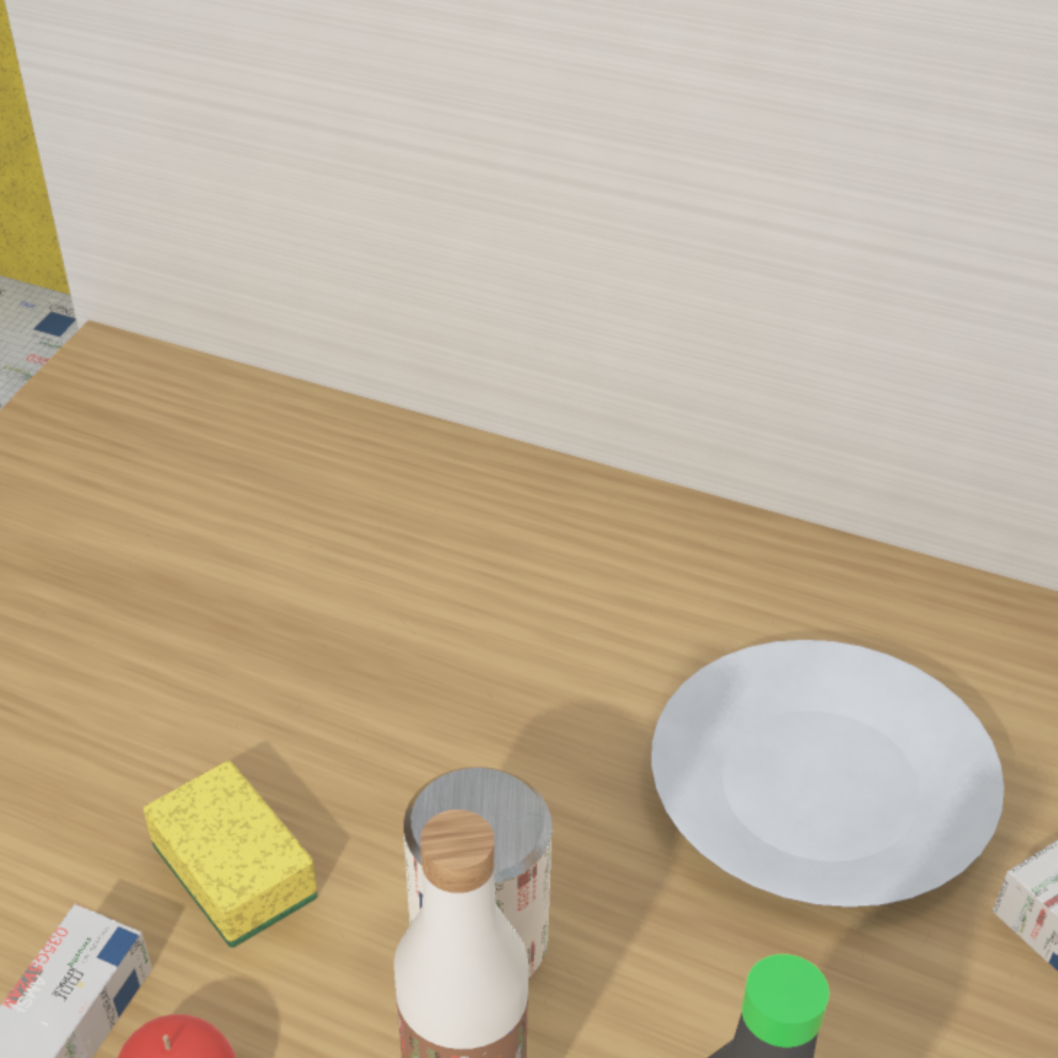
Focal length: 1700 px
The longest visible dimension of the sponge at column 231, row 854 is 9.6 centimetres.
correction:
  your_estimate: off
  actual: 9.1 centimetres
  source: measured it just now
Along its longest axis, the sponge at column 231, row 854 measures 9.1 centimetres.
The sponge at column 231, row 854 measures 6 centimetres across.
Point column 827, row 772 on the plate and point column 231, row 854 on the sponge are 33 centimetres apart.
